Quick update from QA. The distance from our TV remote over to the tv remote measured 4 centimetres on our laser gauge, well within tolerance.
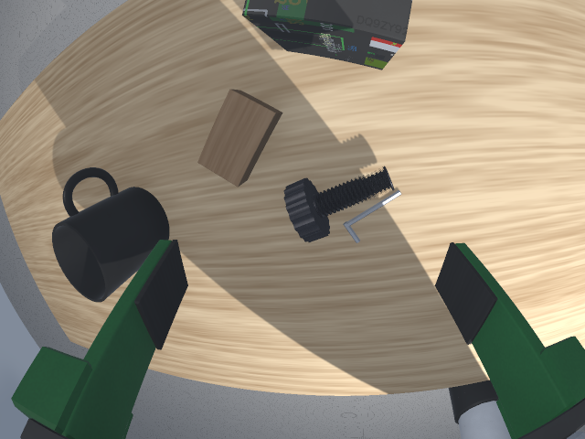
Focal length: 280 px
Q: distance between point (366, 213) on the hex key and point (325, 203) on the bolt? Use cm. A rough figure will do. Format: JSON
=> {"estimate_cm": 5}
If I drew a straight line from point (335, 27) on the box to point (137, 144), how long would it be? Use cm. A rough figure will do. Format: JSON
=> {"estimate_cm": 23}
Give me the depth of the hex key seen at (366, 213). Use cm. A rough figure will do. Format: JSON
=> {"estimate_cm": 23}
